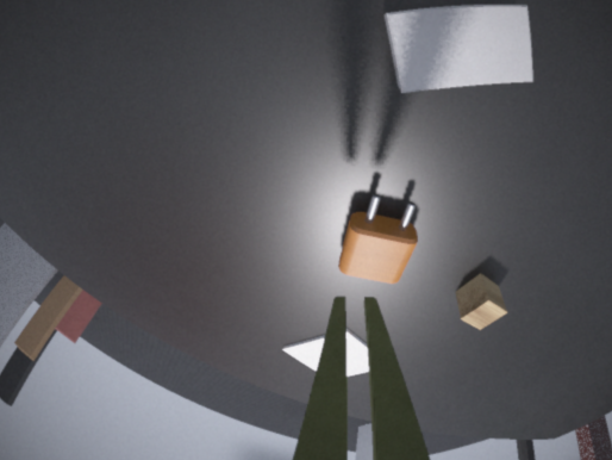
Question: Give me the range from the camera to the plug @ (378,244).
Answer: 15.6 centimeters

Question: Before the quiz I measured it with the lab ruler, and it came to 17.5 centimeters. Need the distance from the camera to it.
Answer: 17.5 centimeters

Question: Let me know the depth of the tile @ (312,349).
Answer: 30.1 centimeters

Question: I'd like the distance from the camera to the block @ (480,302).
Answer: 18.9 centimeters

